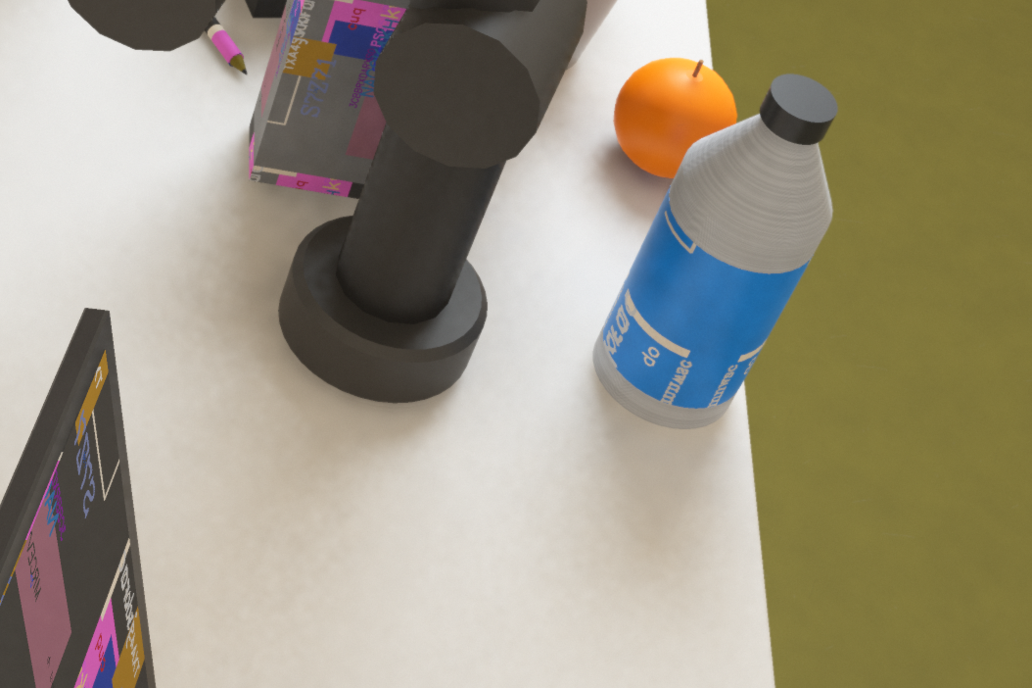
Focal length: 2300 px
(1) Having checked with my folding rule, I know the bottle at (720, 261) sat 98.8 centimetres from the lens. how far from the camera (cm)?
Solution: No need to estimate: it's 98.8 centimetres.
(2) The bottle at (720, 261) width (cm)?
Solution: 6.8 centimetres
